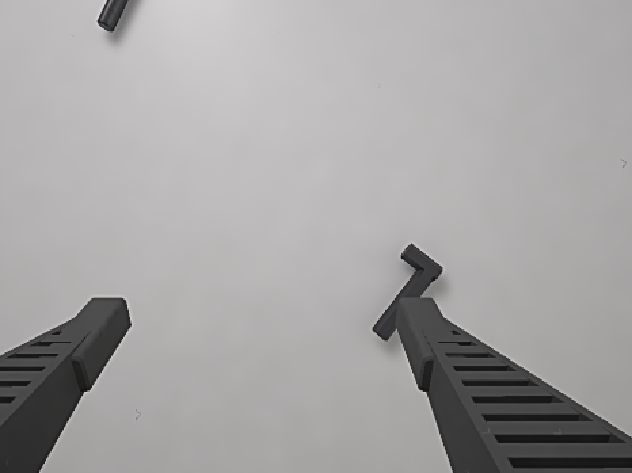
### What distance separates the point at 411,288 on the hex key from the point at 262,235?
Roughly 3.2 inches

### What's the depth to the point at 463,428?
Roughly 2.6 inches

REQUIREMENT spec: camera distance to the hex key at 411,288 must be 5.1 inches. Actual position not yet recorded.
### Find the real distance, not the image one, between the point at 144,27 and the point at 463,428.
Roughly 9.7 inches

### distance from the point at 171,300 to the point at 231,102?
Roughly 4.6 inches

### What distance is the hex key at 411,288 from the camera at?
Roughly 7.2 inches

